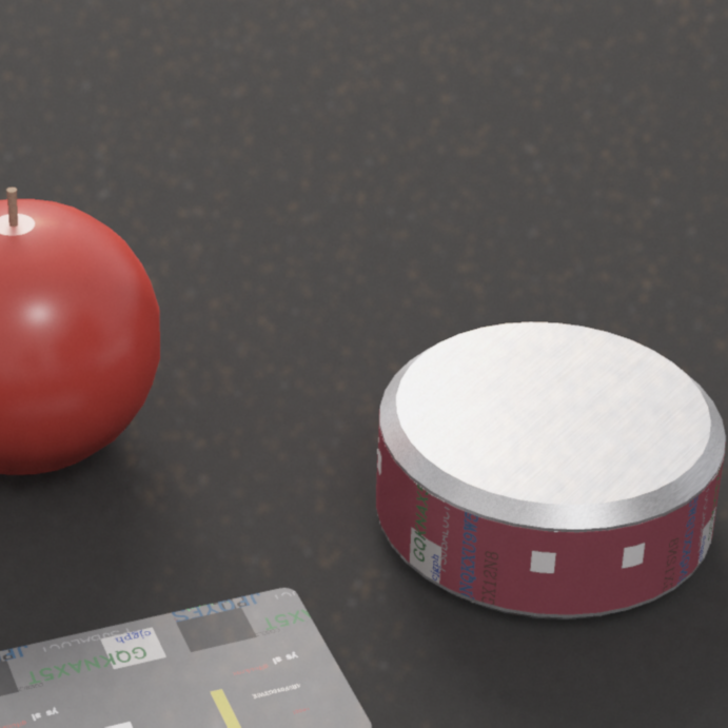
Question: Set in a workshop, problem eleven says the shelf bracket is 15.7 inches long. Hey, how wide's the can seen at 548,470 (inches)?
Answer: 3.2 inches

